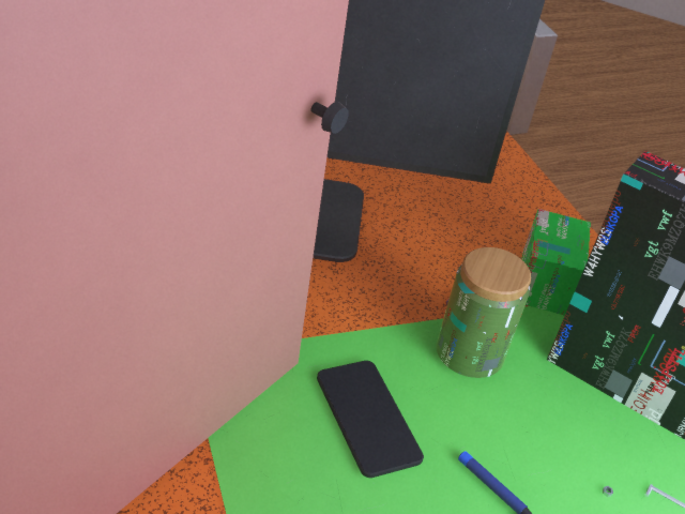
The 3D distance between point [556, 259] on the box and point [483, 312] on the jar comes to 183 millimetres.
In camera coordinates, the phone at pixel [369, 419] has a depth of 961 millimetres.
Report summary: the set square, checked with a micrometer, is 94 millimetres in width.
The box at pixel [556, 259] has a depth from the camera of 1095 millimetres.
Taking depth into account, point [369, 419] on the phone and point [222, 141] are 405 millimetres apart.
